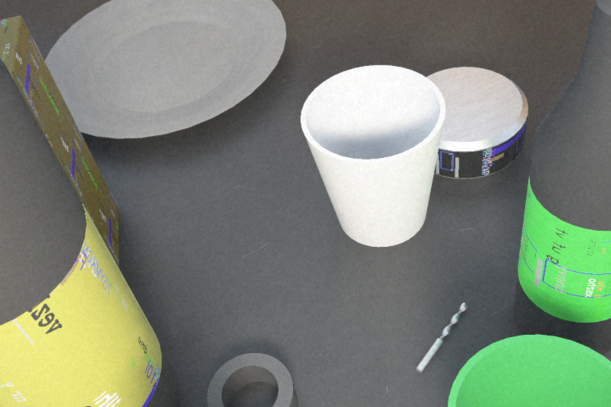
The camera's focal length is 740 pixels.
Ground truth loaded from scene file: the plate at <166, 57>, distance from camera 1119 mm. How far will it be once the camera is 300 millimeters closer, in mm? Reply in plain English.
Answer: Going by the figure you gave, it's 819 millimeters.
